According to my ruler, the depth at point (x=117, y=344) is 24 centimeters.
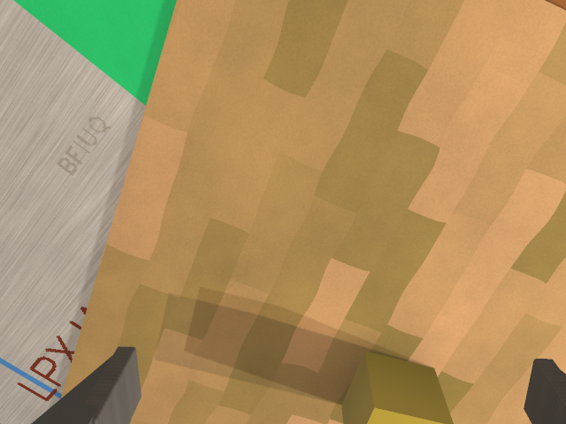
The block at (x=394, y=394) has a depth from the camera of 22 centimeters.
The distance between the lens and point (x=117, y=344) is 24 centimeters.
